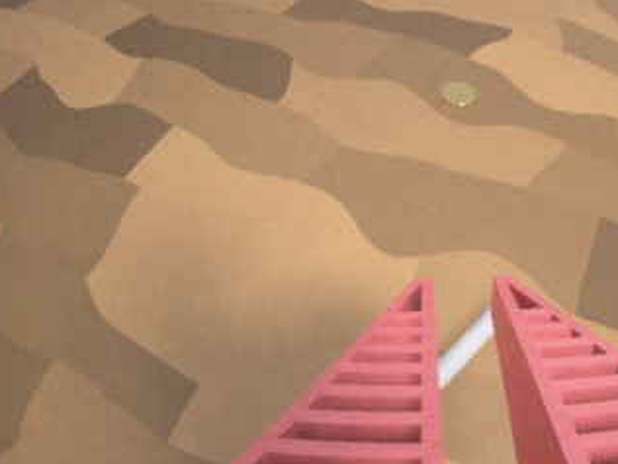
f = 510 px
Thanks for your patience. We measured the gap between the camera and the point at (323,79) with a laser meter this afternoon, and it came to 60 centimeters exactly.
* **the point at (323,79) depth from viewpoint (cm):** 60
